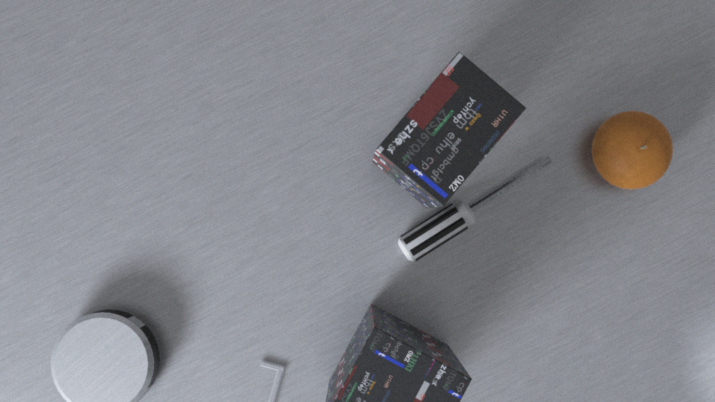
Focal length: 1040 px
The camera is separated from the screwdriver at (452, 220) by 864 millimetres.
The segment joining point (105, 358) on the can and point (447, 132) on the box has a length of 348 millimetres.
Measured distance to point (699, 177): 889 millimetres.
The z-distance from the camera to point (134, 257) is 888 millimetres.
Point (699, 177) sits 889 millimetres from the camera.
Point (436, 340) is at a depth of 864 millimetres.
